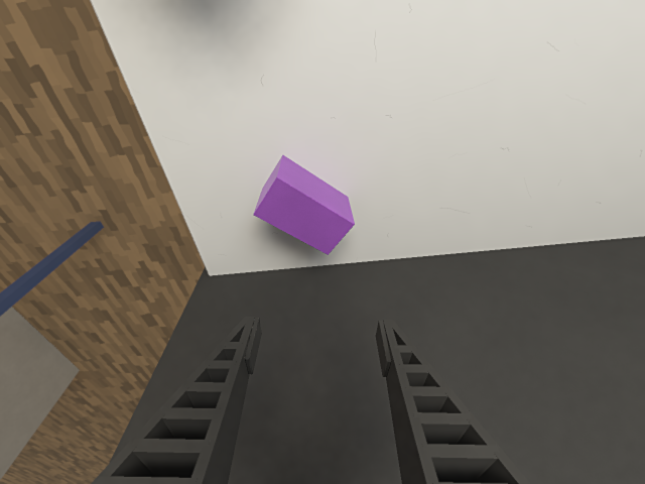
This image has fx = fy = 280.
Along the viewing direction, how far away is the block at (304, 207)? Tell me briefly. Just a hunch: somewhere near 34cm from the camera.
23.1cm, roughly.
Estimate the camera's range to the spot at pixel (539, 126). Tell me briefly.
About 25.4cm from the camera.
